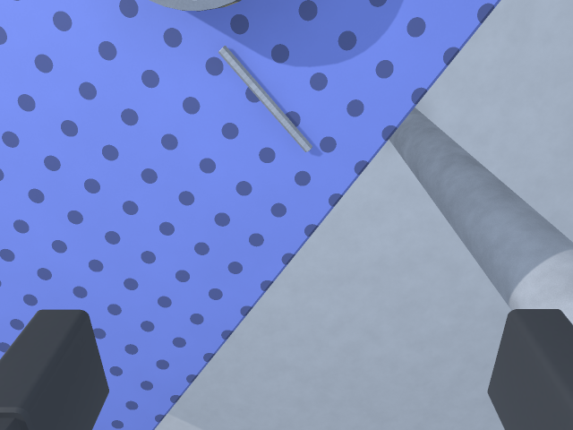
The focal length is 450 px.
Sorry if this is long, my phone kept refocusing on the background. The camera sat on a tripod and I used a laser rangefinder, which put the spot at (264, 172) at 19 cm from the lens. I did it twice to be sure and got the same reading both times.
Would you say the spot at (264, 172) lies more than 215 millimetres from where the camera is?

no

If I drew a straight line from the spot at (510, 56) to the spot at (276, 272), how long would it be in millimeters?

712 millimetres

